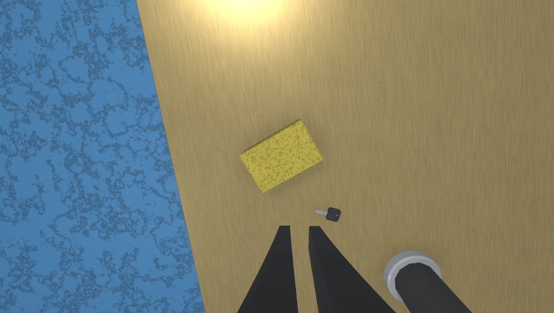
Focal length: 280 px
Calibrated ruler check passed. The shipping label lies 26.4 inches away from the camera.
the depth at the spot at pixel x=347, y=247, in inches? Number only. 18.6
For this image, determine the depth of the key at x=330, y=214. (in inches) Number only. 18
